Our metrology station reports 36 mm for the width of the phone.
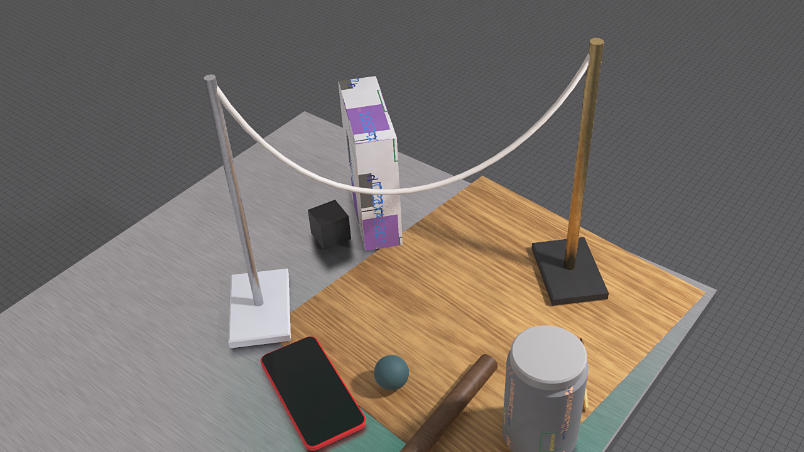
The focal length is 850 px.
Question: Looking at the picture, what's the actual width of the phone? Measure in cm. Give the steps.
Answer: Actual span = 3.6 cm (your figure)
There's nothing to calculate: the width is 3.6 cm.
